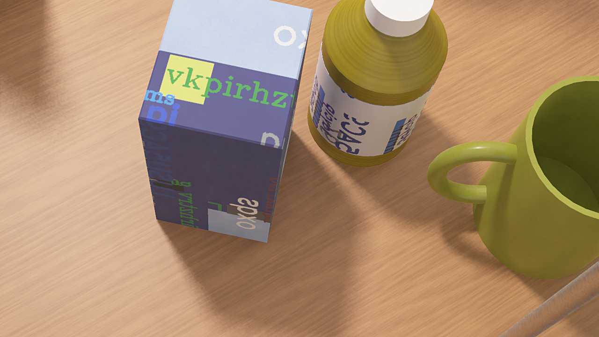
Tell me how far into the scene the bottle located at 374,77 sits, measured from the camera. 412 millimeters
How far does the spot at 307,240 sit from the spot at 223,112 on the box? 132 millimeters
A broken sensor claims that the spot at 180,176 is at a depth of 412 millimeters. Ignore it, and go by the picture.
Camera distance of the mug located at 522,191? 419 millimeters
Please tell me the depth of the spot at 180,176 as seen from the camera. 409 millimeters
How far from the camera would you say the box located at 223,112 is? 364 millimeters
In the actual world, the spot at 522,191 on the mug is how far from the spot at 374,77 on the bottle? 91 millimeters
